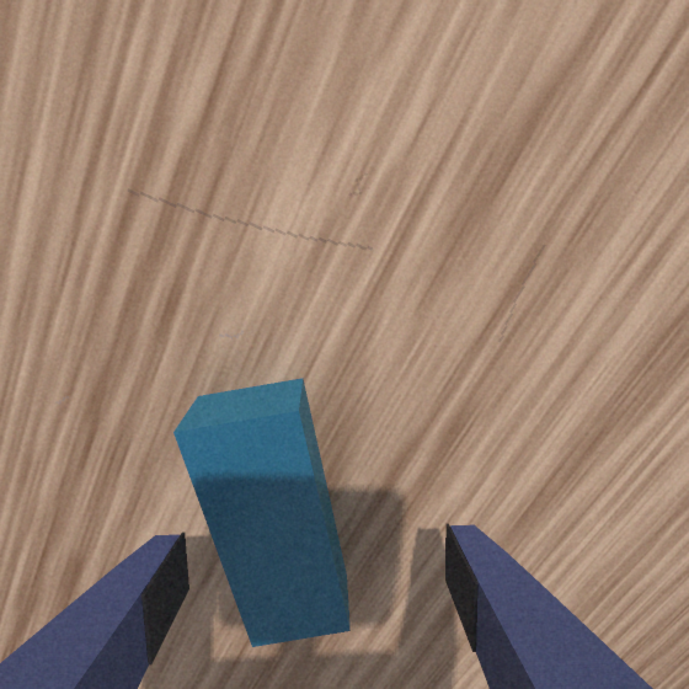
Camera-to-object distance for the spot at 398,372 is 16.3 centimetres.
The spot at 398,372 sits 16.3 centimetres from the camera.
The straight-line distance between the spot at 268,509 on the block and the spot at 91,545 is 10.5 centimetres.
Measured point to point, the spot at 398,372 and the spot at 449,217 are 6.5 centimetres apart.
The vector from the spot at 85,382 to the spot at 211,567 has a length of 11.1 centimetres.
